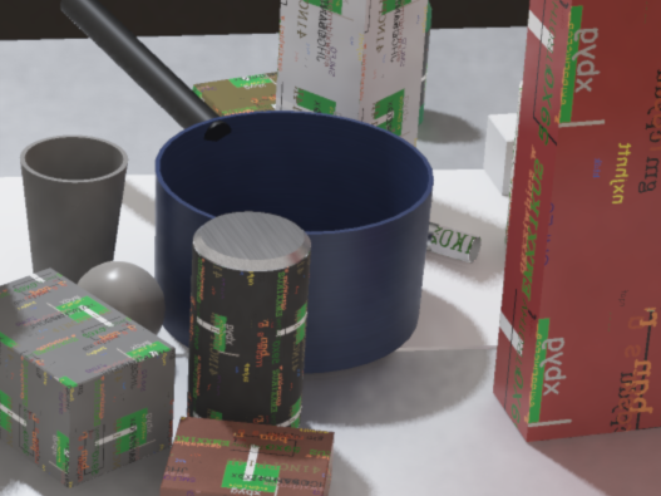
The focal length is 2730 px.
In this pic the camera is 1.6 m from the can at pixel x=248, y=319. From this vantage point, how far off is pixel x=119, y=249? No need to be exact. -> 1.9 m
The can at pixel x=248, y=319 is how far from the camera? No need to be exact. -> 1.6 m
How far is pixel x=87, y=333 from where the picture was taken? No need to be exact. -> 1.6 m
